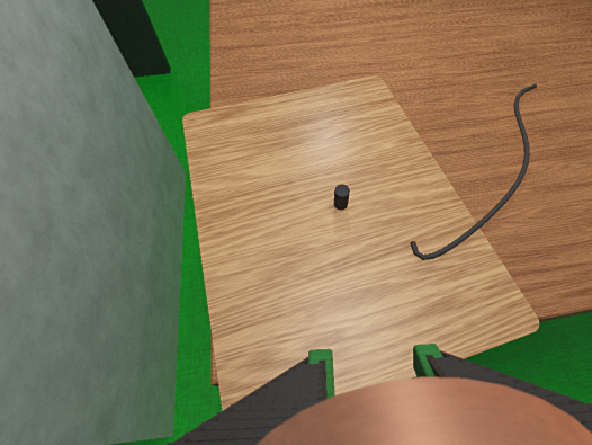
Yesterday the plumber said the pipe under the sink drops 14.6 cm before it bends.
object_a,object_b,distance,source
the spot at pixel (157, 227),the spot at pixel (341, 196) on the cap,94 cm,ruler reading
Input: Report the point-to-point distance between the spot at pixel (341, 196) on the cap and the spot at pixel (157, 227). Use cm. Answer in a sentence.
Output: The stated value is 94 centimetres.
